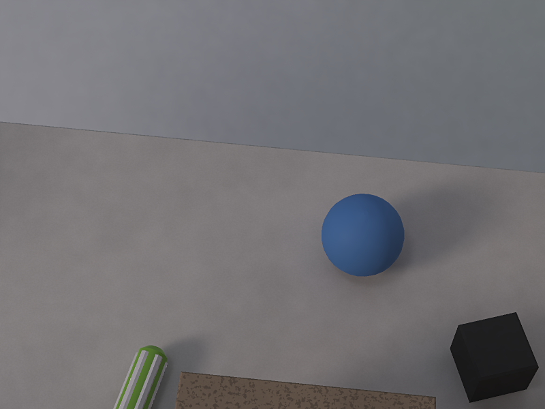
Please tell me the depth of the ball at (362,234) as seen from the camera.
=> 50.8 centimeters
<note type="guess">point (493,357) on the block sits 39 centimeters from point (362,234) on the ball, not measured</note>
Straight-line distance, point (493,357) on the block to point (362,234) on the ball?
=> 8.6 centimeters
